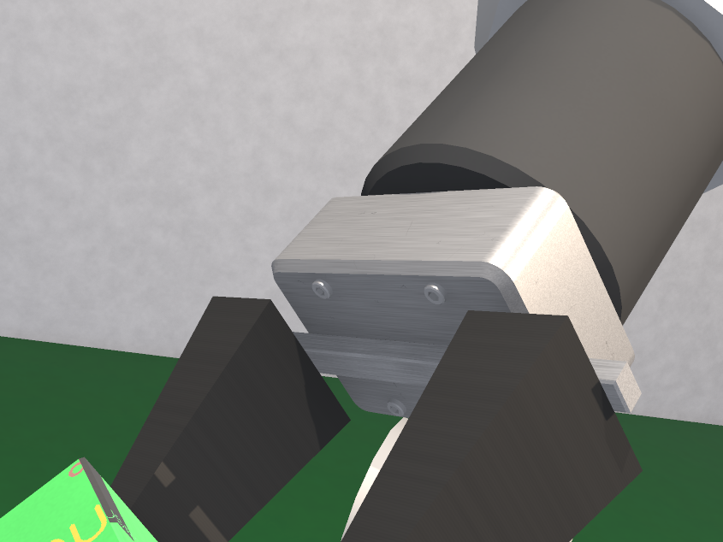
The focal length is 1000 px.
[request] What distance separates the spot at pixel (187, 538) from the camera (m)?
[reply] 0.217 m
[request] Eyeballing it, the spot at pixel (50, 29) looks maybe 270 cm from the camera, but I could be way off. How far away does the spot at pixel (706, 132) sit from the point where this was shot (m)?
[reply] 0.245 m
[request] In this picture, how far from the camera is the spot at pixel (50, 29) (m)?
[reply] 2.912 m
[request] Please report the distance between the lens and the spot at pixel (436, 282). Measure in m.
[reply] 0.2 m
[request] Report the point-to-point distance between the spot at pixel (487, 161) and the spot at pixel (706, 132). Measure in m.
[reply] 0.066 m
